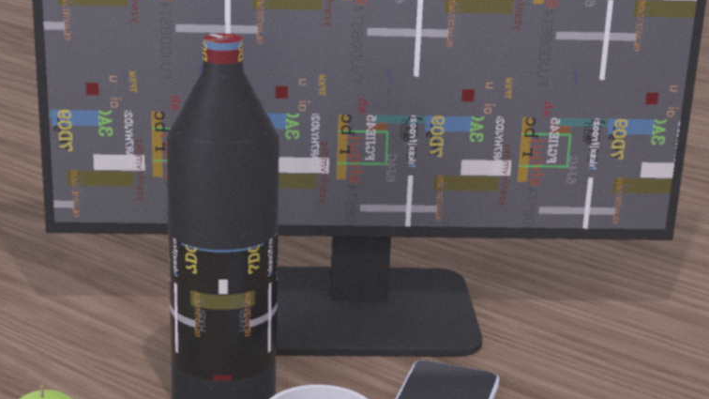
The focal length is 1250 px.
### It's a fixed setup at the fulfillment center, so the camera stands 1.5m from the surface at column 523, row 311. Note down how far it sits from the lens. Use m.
1.5

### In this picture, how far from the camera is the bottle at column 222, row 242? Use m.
1.174

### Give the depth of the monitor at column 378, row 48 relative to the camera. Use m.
1.352

